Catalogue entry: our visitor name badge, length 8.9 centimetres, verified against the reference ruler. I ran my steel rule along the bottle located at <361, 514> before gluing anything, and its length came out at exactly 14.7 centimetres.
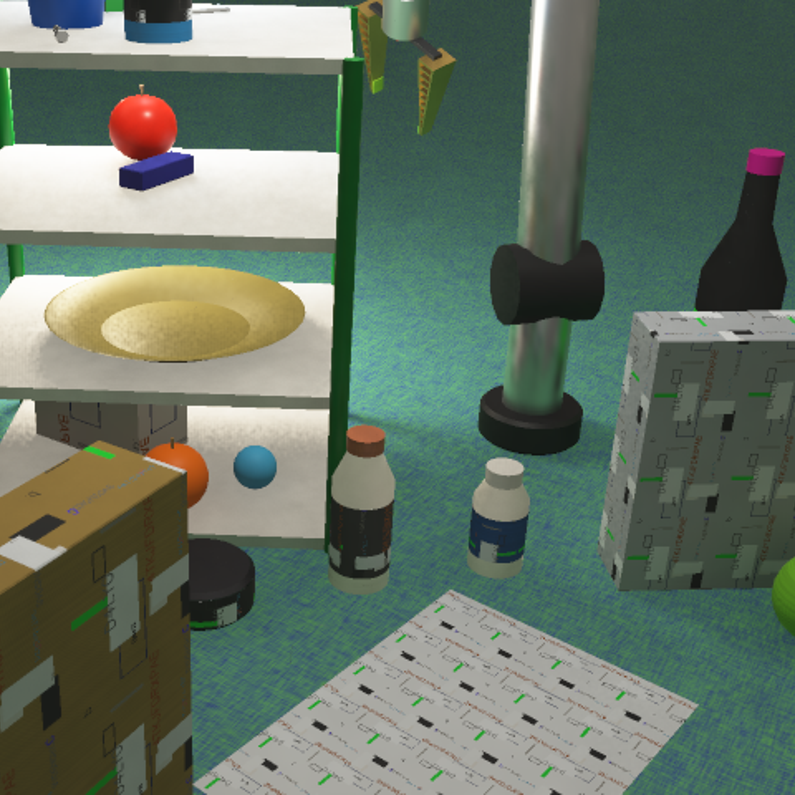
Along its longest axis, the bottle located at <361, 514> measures 14.7 centimetres.
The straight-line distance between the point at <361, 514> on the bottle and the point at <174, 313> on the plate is 31.1 centimetres.
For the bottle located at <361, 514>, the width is 5 centimetres.
